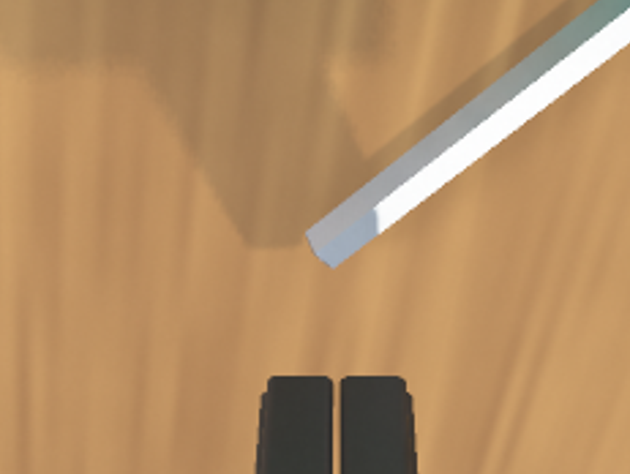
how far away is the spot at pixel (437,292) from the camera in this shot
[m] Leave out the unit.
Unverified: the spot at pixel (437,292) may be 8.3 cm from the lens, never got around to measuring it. 0.151
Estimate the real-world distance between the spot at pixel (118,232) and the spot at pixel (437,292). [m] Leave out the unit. 0.041
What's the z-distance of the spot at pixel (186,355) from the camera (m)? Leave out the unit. 0.156
